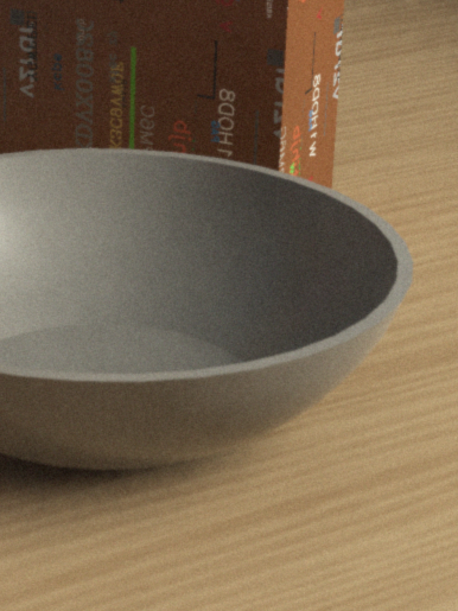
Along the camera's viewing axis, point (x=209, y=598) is 0.329 m out.
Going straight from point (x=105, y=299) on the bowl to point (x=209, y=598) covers 0.112 m.
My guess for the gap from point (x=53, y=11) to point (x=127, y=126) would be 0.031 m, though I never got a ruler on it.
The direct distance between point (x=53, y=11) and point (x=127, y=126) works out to 0.034 m.
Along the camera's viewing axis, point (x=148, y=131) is 0.485 m out.
